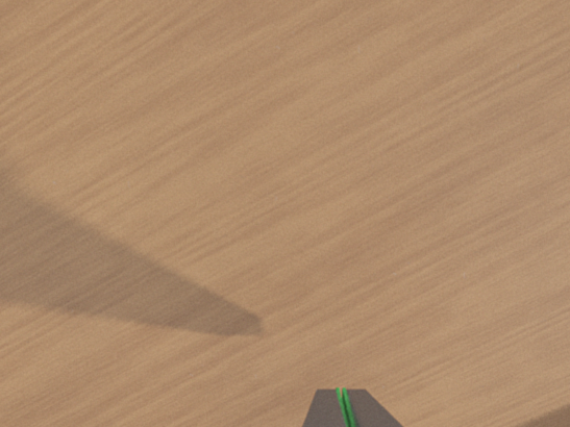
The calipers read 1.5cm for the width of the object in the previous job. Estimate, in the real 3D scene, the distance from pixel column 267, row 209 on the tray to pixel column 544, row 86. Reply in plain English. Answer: They're about 7.3cm apart.
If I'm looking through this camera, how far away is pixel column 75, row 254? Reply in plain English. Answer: 9.7cm or so.
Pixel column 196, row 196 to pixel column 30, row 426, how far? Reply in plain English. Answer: Straight line: 9cm.
